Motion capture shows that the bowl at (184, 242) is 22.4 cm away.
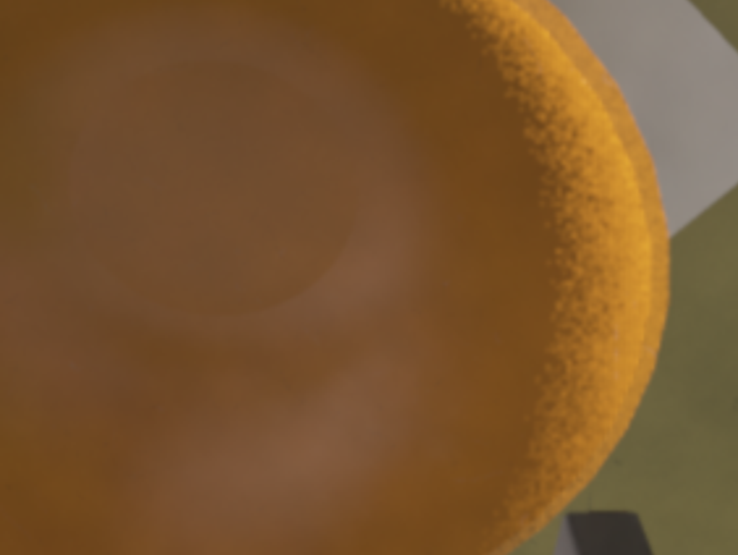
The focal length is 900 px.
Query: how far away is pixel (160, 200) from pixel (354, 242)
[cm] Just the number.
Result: 4.9
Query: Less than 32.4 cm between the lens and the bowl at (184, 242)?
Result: yes
